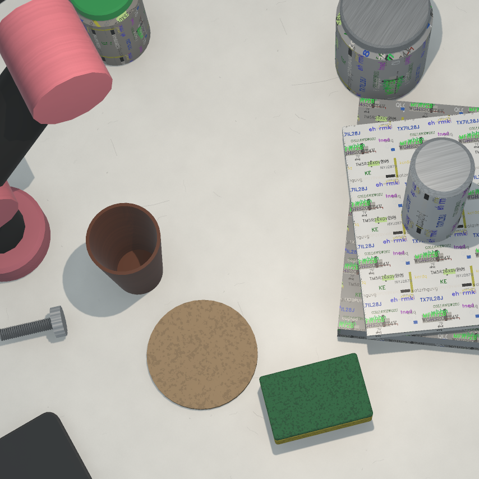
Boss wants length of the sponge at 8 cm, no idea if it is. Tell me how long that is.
Roughly 9.1 cm
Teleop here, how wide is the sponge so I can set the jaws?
Roughly 6.2 cm
